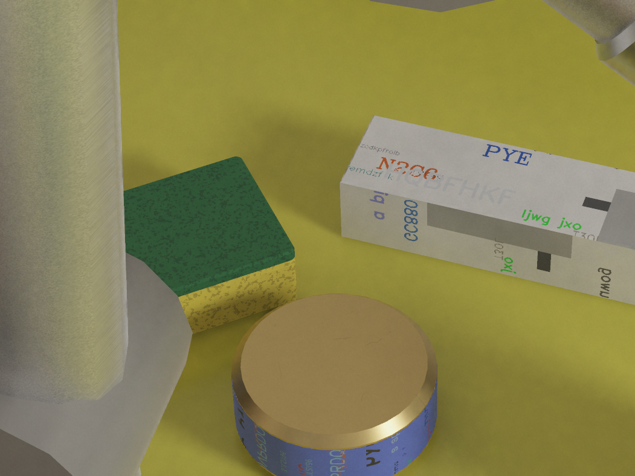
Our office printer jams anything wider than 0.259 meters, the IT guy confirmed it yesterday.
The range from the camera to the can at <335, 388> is 0.948 meters.
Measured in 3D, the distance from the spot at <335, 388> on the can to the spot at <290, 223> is 0.136 meters.
